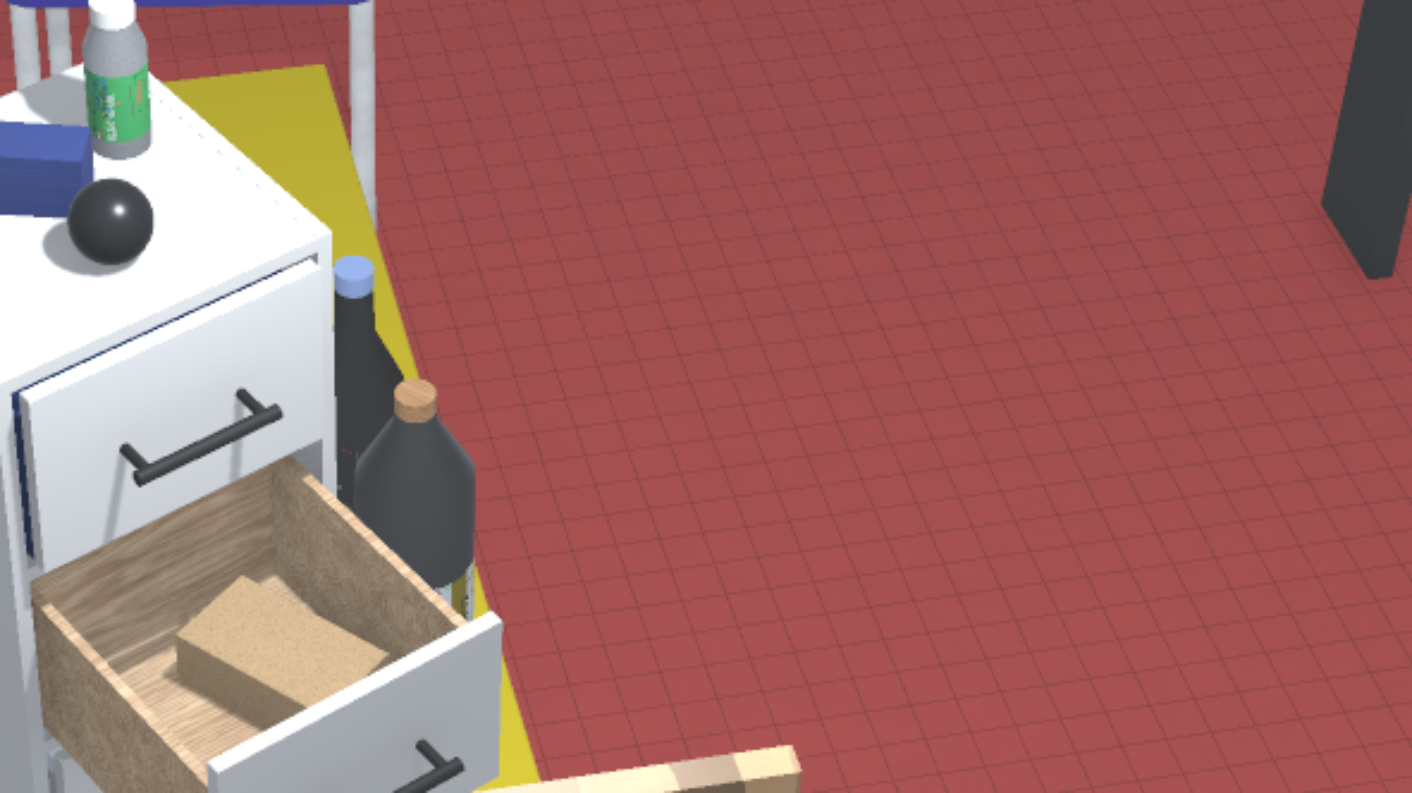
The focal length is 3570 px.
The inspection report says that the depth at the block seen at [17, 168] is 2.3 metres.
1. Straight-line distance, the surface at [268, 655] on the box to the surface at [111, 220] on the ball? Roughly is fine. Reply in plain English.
It comes to 0.3 metres.
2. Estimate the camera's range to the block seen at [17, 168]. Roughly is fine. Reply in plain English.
2.3 metres.
